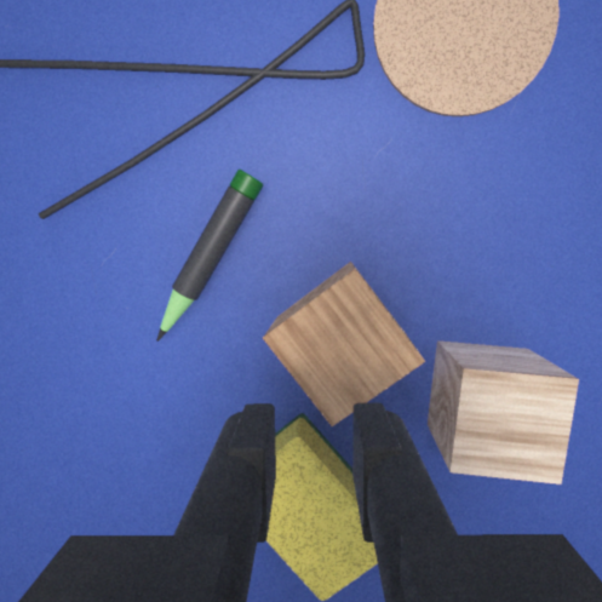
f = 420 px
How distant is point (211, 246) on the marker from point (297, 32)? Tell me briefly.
Straight line: 12.9 cm.
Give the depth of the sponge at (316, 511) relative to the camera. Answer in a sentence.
It's roughly 23.9 cm from the lens.
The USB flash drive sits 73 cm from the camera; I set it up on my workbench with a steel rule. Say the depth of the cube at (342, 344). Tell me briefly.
20.1 cm from the camera.
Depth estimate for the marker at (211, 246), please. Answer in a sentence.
It's about 23.9 cm away.
